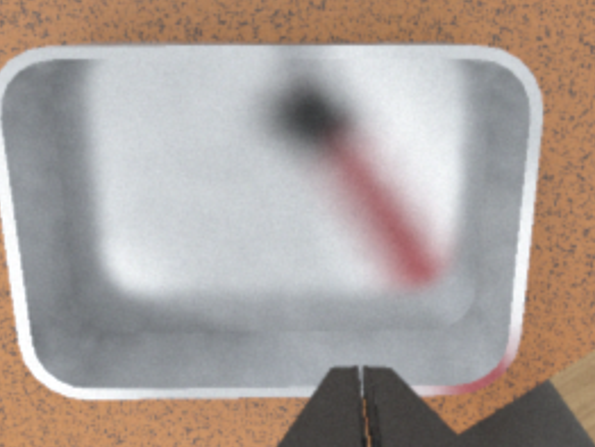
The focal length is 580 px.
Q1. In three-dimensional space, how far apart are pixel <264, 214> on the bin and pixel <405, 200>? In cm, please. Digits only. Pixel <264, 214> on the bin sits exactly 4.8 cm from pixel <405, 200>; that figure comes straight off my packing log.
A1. 4.8

